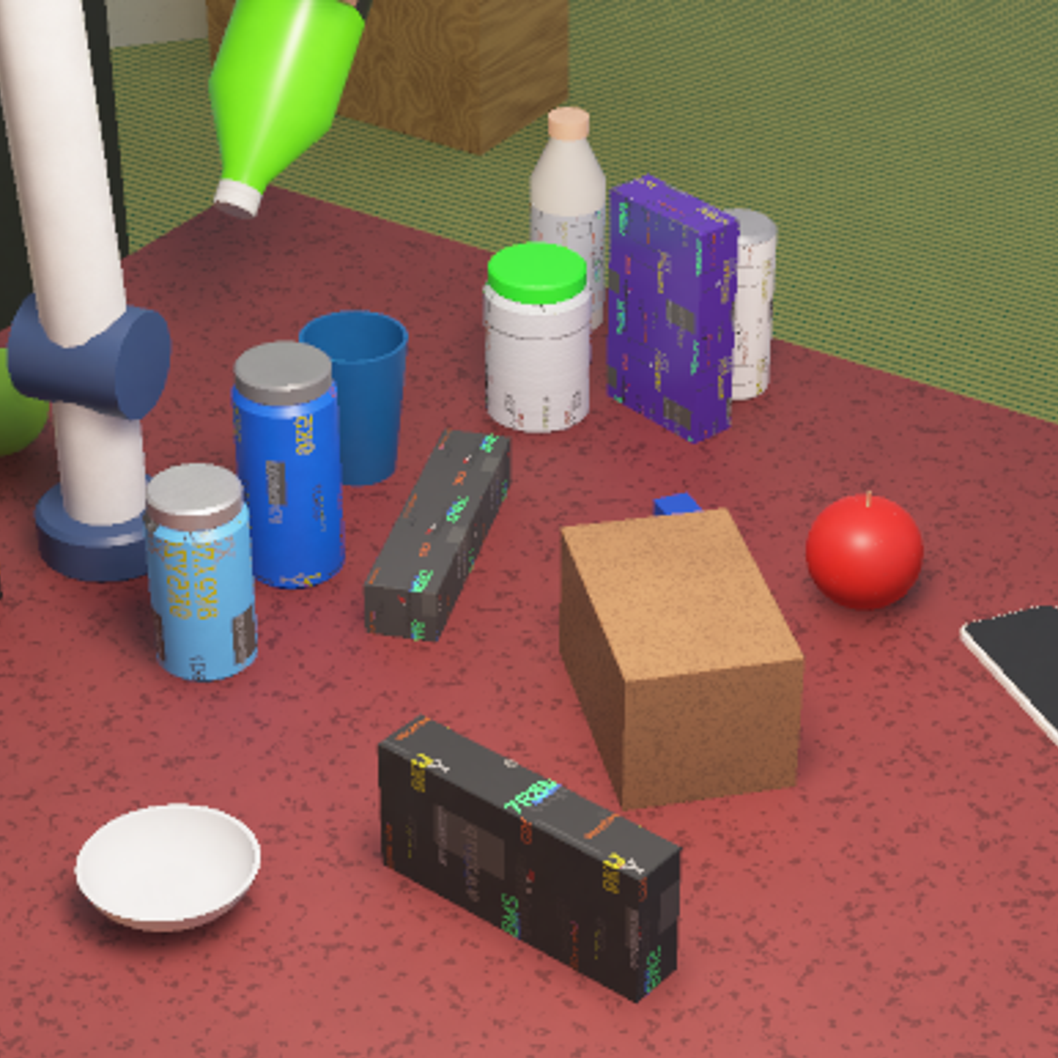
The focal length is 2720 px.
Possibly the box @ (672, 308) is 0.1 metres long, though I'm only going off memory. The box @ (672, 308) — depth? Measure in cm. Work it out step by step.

True span ≈ 17.2 cm
Opposite edges: (665, 424), (676, 189)
Span in pixels = √((676 − 665)² + (424 − 189)²) = 235 px
Distance = focal length × true span ÷ span in pixels = 2720 × 17.2 ÷ 235 = 199.1 cm
